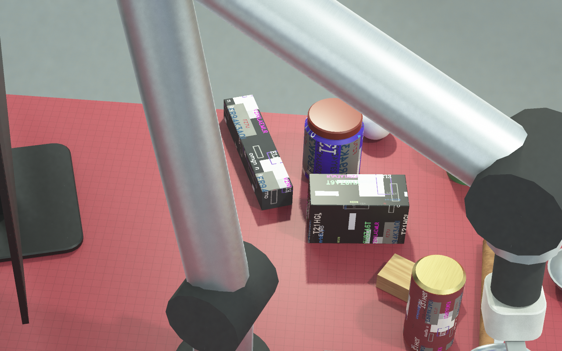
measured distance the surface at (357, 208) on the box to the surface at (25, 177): 0.48 m
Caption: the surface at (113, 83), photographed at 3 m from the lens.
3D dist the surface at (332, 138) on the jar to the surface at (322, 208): 0.11 m
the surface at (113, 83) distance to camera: 3 m
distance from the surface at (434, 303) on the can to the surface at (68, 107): 0.7 m
